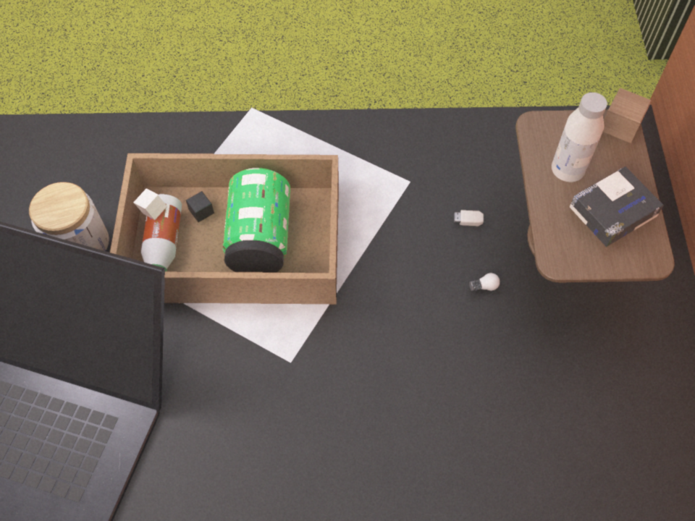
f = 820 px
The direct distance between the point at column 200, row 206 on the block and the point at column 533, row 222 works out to 46.8 cm.
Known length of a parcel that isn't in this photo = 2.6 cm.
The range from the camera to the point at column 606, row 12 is 243.8 cm.
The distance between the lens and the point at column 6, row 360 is 107.5 cm.
